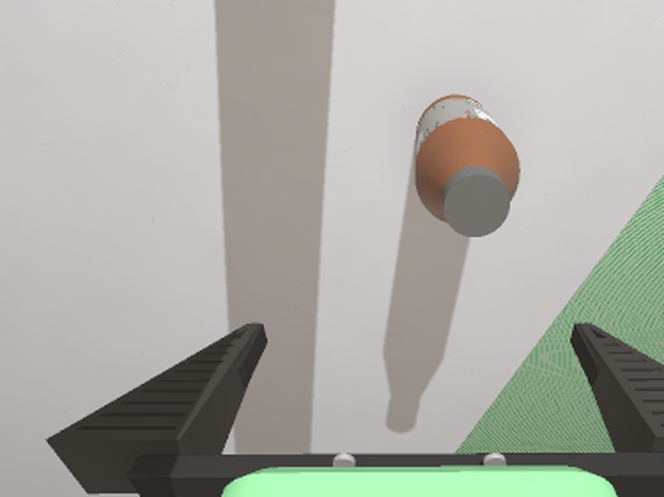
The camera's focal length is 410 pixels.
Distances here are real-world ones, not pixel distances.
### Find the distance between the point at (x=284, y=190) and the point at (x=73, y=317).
25.3 cm.

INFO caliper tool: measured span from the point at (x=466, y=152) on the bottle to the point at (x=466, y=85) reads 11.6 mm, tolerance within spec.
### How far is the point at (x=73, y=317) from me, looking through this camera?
44.9 cm.

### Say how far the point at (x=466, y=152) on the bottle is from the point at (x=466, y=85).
11.6 mm can't be right. It looks like about 11.6 cm.

